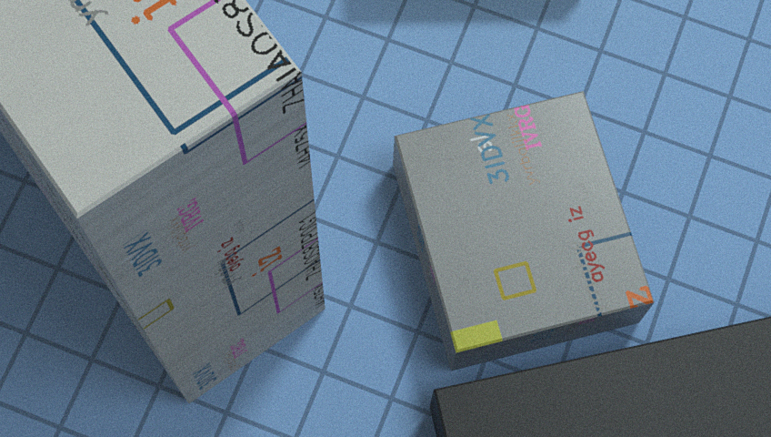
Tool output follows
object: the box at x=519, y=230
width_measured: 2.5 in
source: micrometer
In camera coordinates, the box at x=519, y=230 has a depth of 16.4 in.
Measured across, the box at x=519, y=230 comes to 2.5 in.
